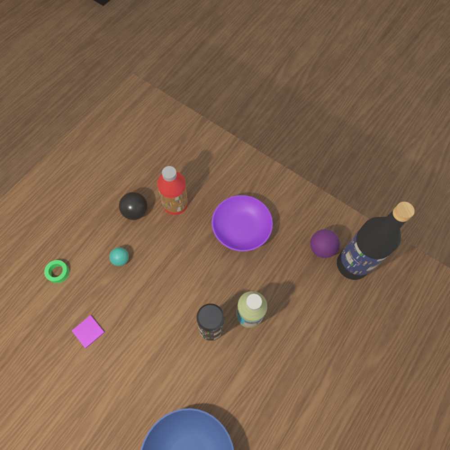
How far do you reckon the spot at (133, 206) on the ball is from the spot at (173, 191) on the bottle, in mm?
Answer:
approx. 108 mm
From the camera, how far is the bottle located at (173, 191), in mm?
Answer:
approx. 936 mm
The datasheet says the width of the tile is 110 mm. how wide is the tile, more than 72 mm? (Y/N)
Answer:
Y
